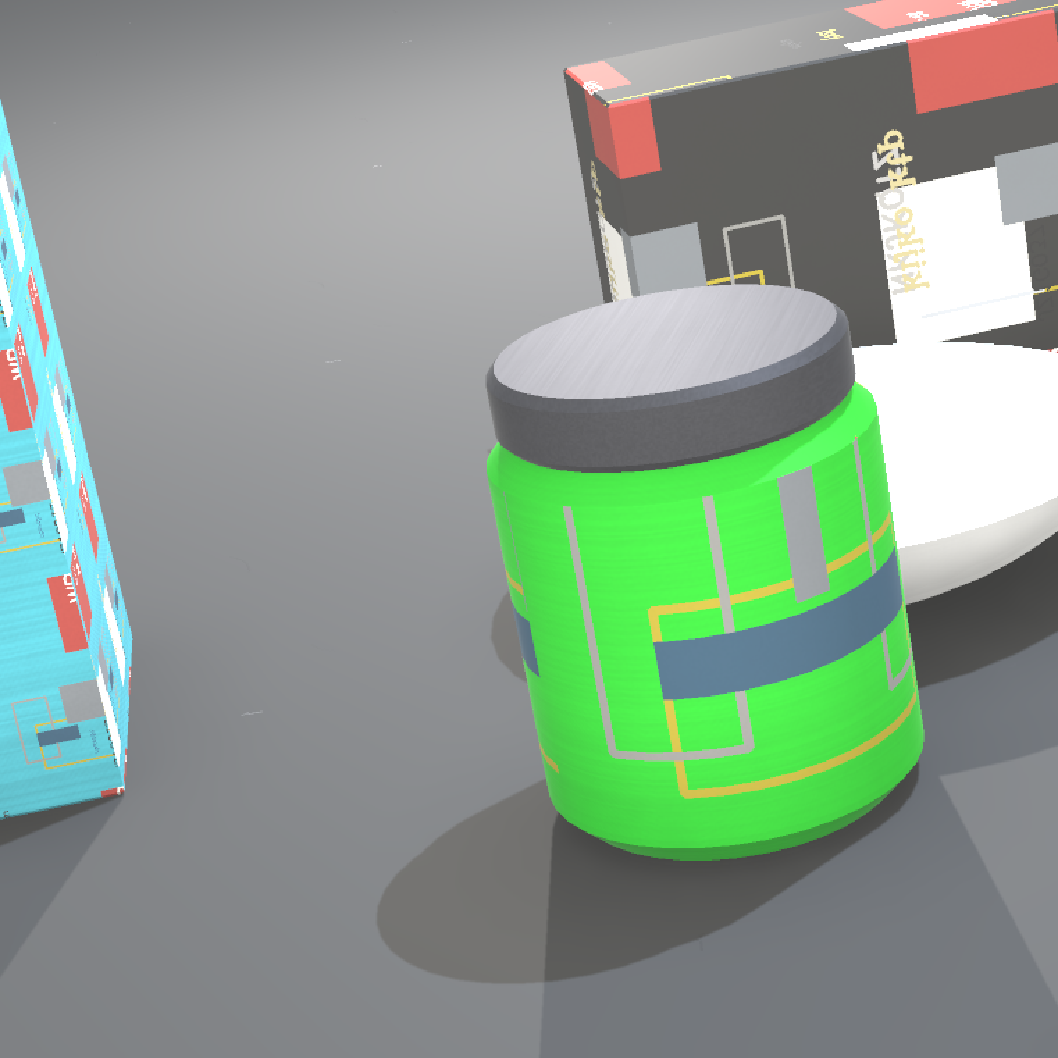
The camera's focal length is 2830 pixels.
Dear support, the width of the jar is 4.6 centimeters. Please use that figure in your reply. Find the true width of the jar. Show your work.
True size = 4.6 cm (from the question)
So the width is 4.6 cm.
